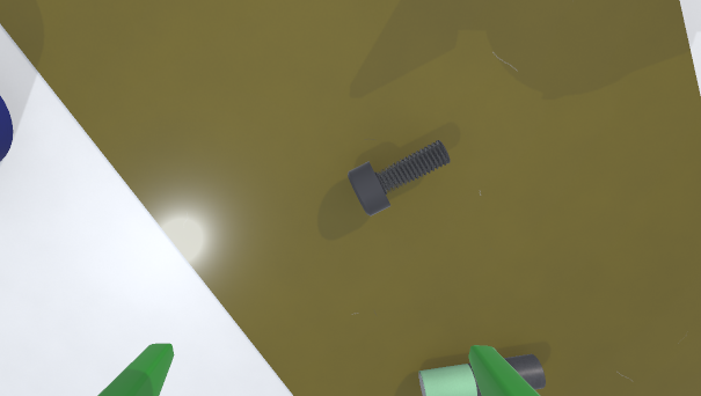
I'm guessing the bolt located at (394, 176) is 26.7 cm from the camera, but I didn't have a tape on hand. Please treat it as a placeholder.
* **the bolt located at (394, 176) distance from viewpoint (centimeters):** 17.4
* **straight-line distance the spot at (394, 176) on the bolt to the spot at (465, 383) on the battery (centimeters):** 12.4
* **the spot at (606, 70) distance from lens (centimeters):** 18.2
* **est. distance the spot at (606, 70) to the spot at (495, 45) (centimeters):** 5.2
